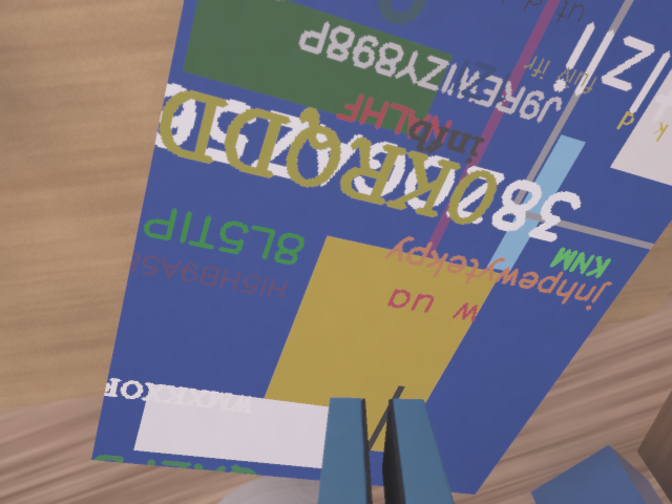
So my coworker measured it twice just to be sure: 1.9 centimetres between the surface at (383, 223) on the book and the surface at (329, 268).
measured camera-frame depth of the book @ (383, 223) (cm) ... 15.6
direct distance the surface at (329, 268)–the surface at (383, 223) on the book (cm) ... 1.9
